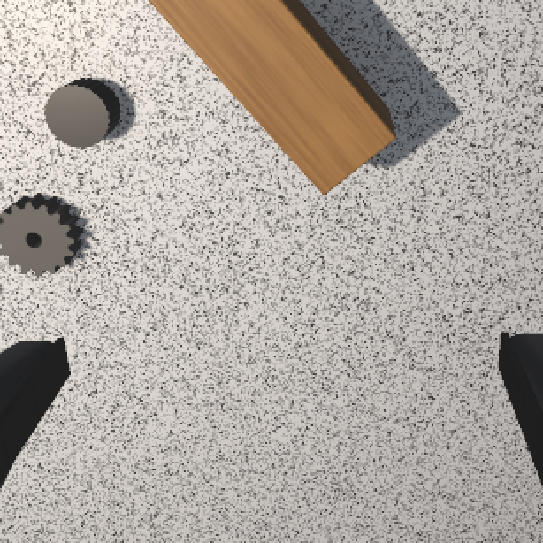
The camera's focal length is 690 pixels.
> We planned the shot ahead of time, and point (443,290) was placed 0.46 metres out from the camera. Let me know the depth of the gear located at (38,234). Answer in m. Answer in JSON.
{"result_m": 0.468}
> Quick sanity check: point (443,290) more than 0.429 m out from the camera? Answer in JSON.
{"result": true}
